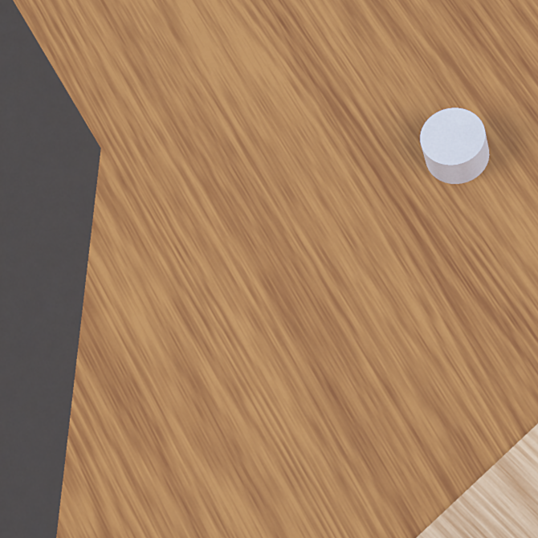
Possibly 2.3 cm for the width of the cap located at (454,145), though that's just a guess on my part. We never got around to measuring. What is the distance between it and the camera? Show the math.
Real size ≈ 1.9 cm
Endpoints: (423, 153), (486, 138)
Apparent size = √((486 − 423)² + (153 − 138)²) = 65 px
Focal length ≈ 1780 px
Depth = focal length × real size ÷ apparent size = 1780 × 1.9 ÷ 65 = 52.0 cm
